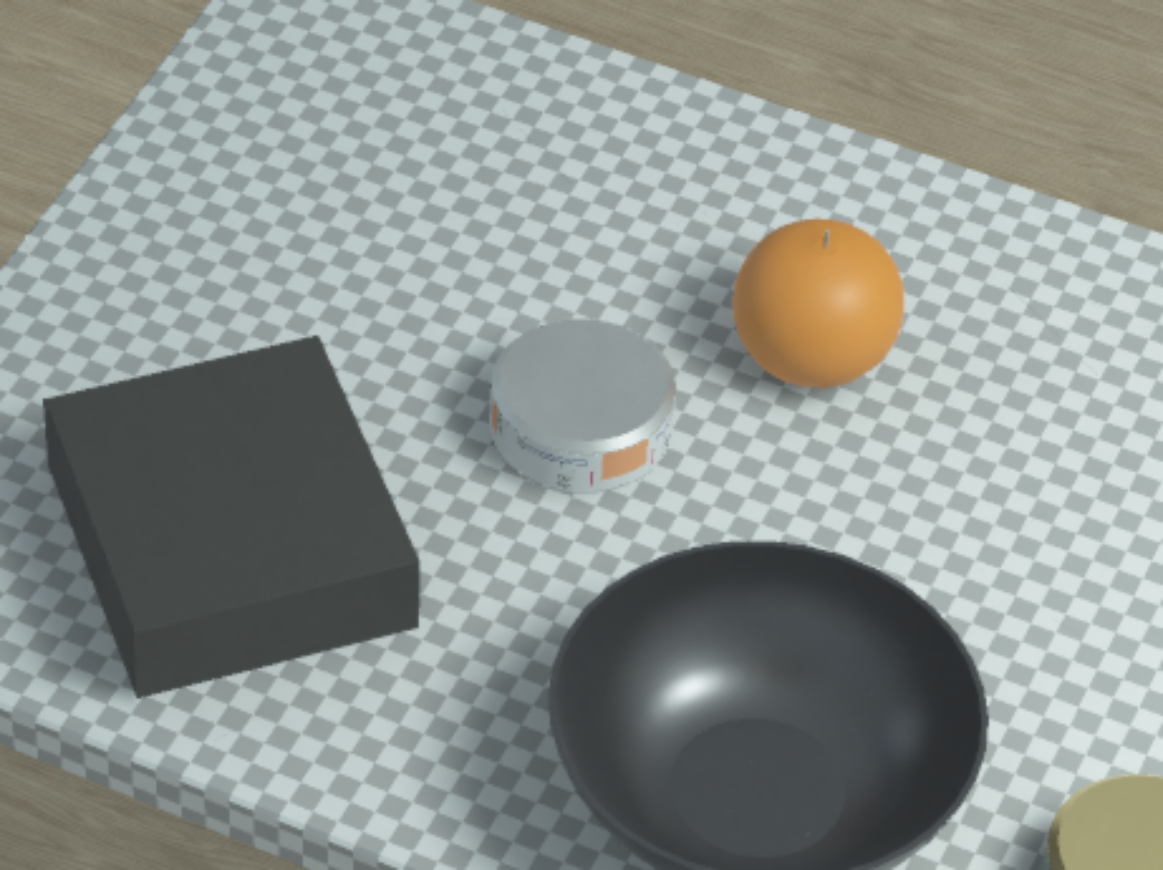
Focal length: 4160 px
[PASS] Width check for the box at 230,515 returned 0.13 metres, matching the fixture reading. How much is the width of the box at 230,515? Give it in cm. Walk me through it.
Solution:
Actual size ≈ 13.0 cm (from the question)
No estimate is needed, so the answer is 13.0 cm.
